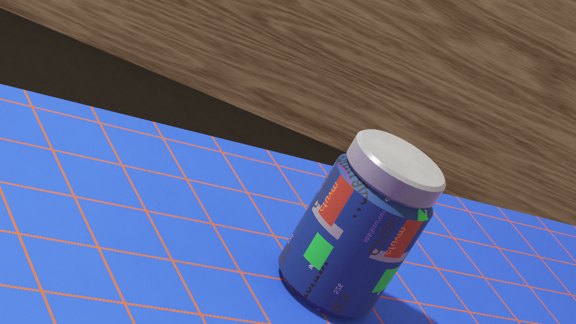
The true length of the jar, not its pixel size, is 11 centimetres.
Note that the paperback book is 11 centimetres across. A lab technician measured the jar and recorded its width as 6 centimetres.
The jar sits 71 centimetres from the camera.
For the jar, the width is 6 centimetres.
